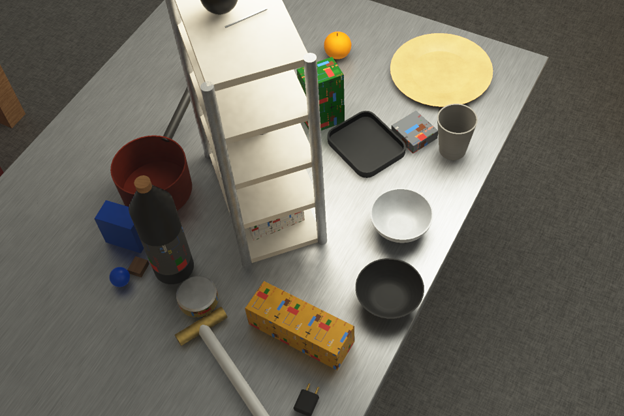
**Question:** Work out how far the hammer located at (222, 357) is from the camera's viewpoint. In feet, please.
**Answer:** 5.2 ft.

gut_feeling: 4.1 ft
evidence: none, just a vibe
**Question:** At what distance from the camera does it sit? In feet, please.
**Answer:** 5.2 ft.

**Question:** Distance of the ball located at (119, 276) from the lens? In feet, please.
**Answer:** 5.5 ft.

